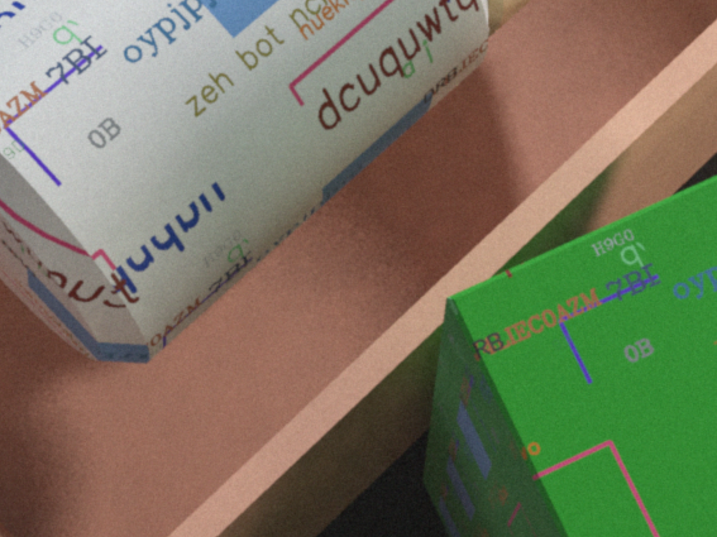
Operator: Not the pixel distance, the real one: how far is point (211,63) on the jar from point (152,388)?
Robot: Approx. 146 mm.
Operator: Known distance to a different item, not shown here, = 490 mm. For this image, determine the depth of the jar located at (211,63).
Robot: Approx. 343 mm.
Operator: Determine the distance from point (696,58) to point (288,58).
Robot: Approx. 77 mm.
